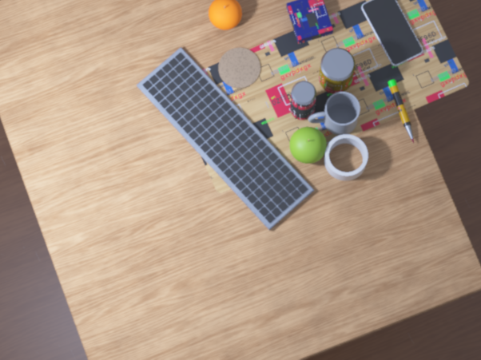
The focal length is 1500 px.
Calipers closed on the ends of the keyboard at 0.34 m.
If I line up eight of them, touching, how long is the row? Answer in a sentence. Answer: Going by the figure you gave, it's 2.72 m.
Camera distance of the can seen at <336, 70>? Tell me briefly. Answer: Depth: 2.51 m.
